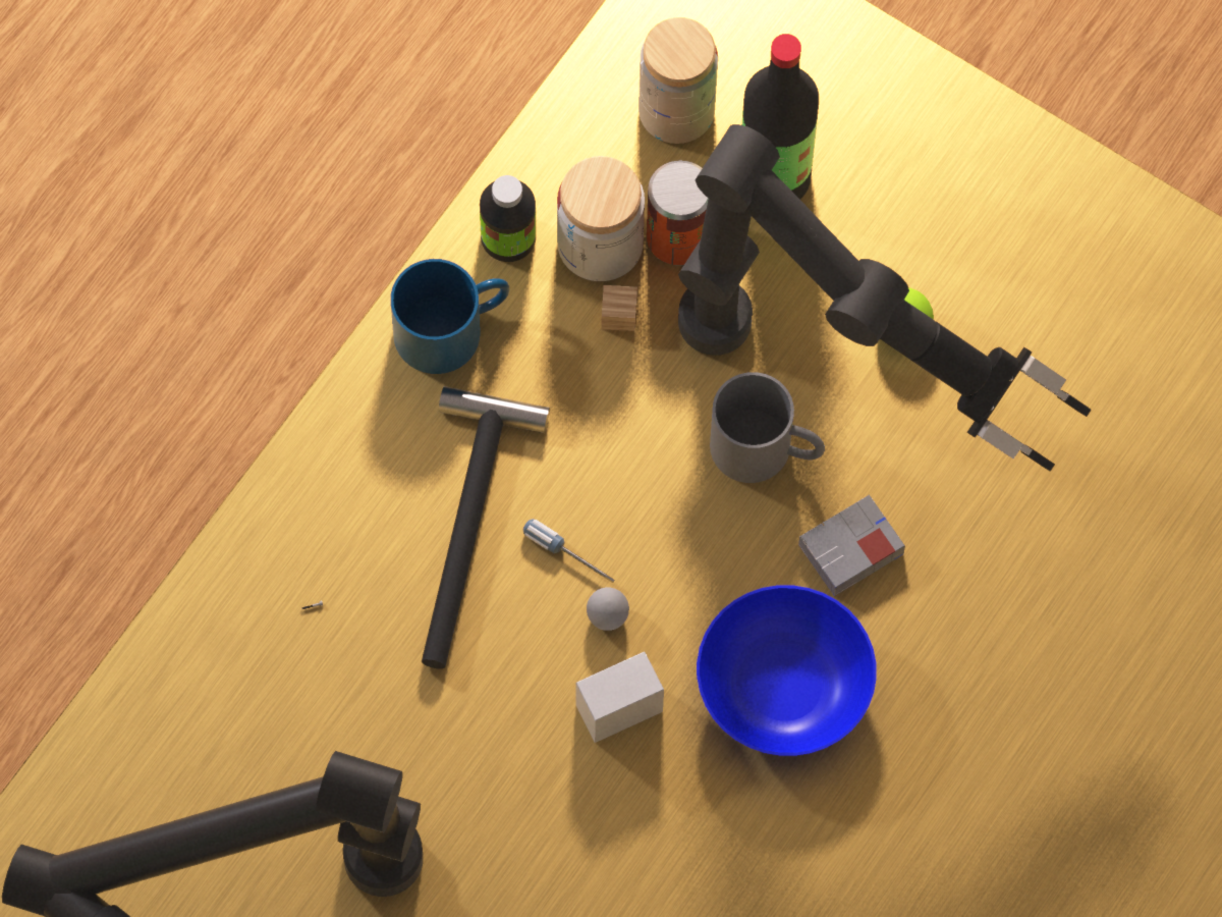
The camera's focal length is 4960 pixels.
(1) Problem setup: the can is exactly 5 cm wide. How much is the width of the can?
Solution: 5 cm
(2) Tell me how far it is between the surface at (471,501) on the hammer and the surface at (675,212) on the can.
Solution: roughly 30 cm
